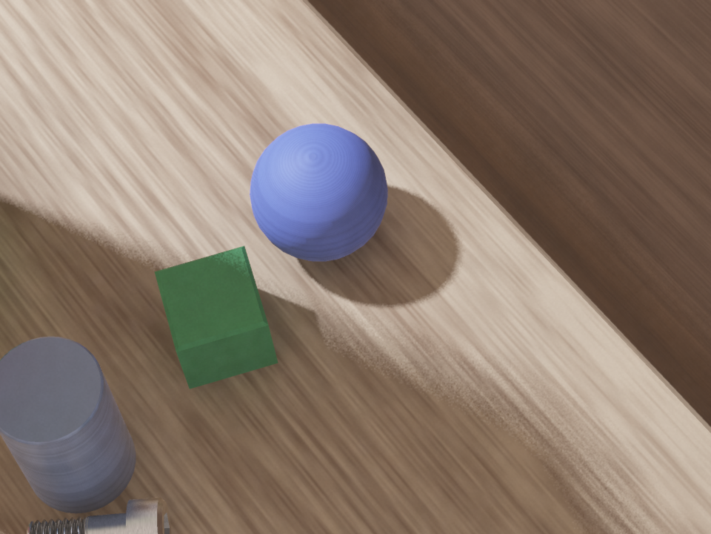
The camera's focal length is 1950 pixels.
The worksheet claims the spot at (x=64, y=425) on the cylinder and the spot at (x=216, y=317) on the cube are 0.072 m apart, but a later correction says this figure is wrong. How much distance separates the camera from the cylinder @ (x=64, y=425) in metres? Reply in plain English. Seen from the camera, the cylinder @ (x=64, y=425) lies at a depth of 0.501 m.
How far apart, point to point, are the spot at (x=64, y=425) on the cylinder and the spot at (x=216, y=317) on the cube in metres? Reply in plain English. Measured in 3D, the distance from the spot at (x=64, y=425) on the cylinder to the spot at (x=216, y=317) on the cube is 0.059 m.
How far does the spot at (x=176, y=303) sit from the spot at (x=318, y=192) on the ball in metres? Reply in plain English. From the spot at (x=318, y=192) on the ball to the spot at (x=176, y=303) it is 0.05 m.
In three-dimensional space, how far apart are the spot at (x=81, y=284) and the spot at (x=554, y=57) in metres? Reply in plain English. Taking depth into account, the spot at (x=81, y=284) and the spot at (x=554, y=57) are 0.615 m apart.
